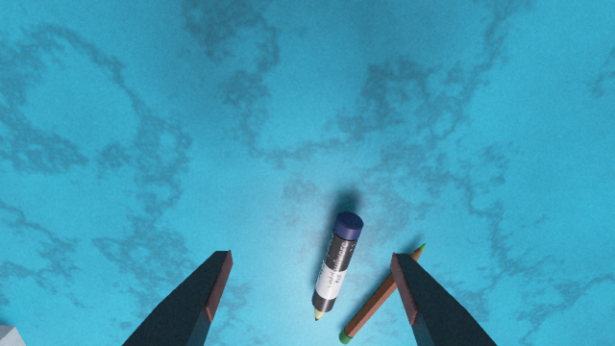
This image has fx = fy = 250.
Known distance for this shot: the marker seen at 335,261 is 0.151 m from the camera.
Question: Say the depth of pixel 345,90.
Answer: 0.12 m from the camera.

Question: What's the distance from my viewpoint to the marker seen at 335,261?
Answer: The stated value is 0.151 m.

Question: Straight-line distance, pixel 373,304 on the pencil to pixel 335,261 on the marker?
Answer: It comes to 0.059 m.

